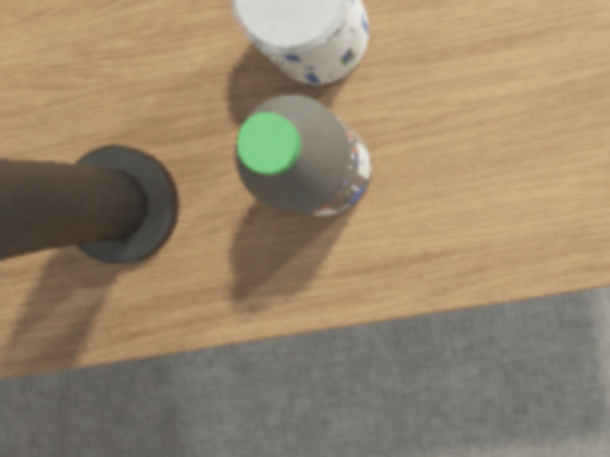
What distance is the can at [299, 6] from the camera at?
about 483 mm
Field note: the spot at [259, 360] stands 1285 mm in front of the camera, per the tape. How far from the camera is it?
1285 mm
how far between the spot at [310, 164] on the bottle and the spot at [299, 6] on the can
about 113 mm
